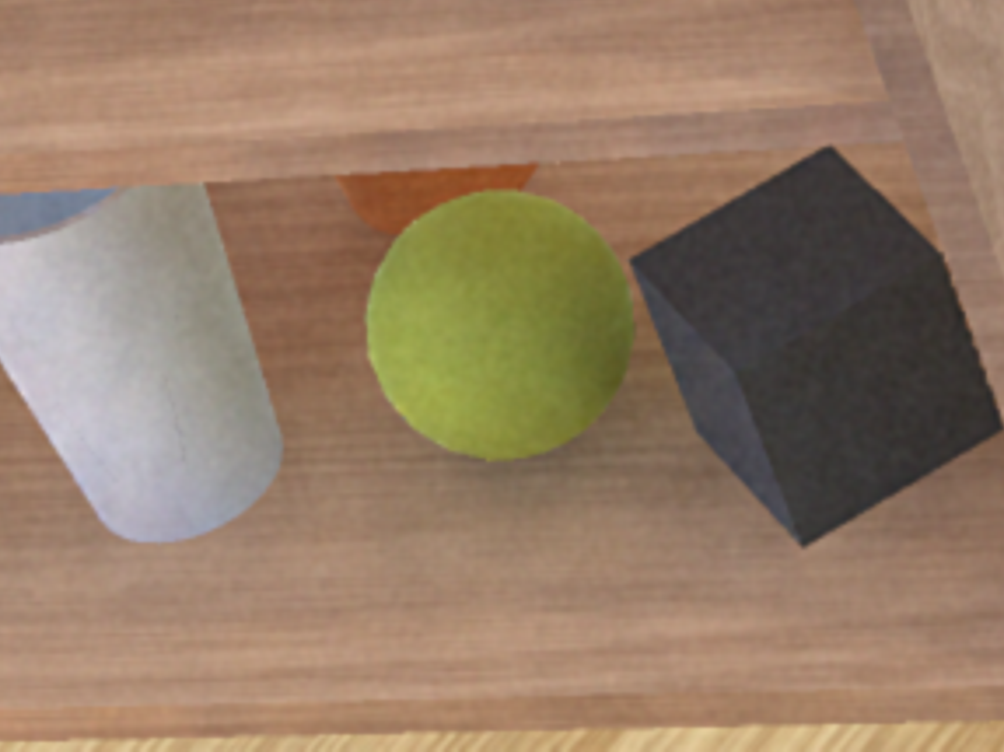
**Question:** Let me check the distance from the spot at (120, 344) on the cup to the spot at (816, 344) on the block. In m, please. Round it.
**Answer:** 0.2 m

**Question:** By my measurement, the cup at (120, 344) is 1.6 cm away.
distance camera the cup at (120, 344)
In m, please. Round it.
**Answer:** Roughly 1.6 m. The 1.6 cm figure must have the wrong number or unit.

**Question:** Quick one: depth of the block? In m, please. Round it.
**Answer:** 1.5 m

